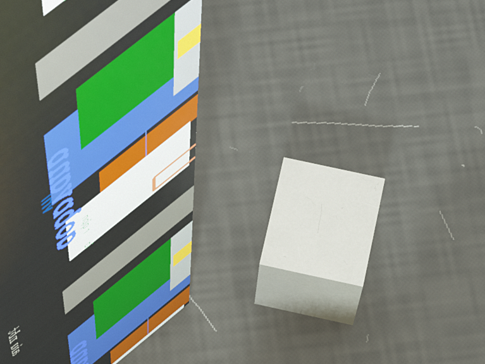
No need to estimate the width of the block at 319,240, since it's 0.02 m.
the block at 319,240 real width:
0.02 m.
